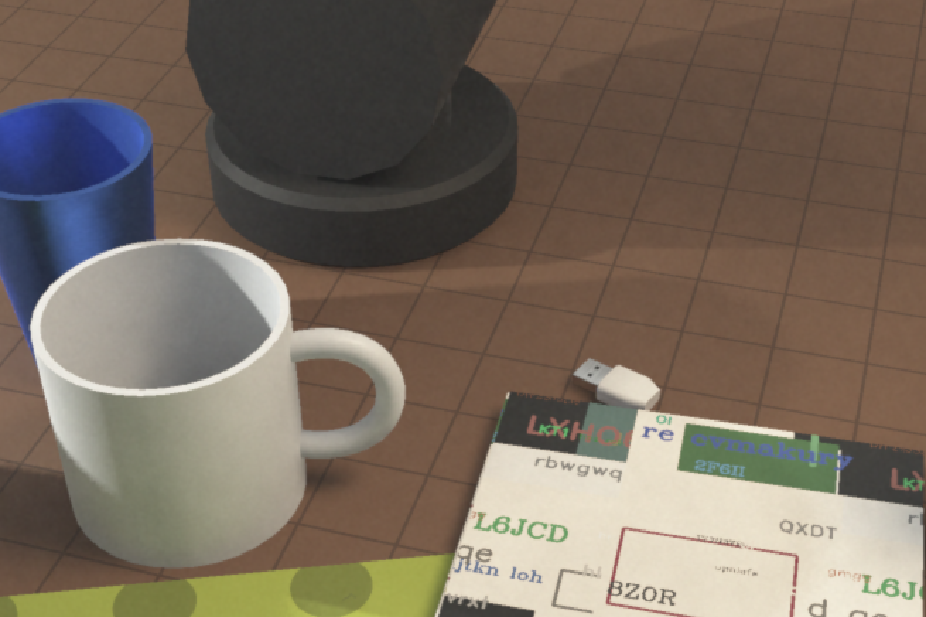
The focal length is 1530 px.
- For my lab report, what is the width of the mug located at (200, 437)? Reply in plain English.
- Somewhere near 11.1 centimetres.
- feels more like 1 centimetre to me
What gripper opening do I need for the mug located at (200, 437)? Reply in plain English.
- 11.1 centimetres, roughly.
